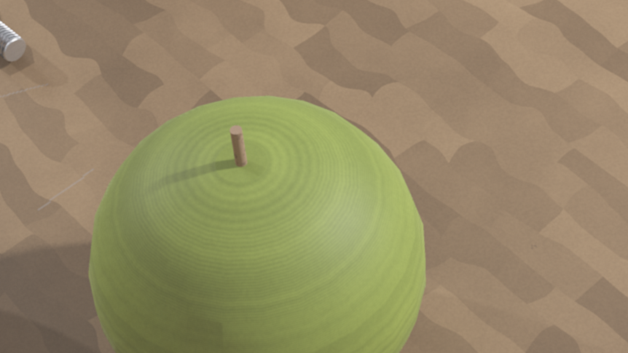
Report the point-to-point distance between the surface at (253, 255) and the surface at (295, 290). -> 1.1 cm
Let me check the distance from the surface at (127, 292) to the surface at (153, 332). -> 1 cm
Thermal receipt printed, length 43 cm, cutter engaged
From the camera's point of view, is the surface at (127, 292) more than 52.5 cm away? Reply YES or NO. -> NO
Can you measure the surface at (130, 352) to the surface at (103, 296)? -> 1.3 cm
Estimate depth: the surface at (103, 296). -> 31 cm
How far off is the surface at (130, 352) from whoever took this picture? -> 30.8 cm
